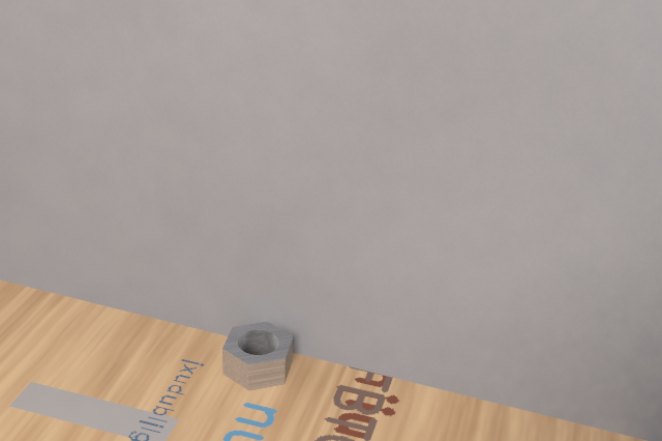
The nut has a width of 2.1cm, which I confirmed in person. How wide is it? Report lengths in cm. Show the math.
Real span = 2.1 cm (from the question)
Answer: 2.1 cm
